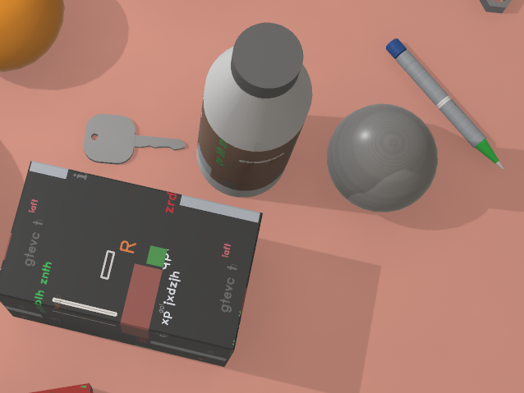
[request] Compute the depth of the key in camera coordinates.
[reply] 24.1 inches.
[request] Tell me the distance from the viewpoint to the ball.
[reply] 21.8 inches.
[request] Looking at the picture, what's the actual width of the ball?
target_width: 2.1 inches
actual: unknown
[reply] 2.2 inches.
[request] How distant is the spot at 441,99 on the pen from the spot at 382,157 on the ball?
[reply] 3.1 inches.
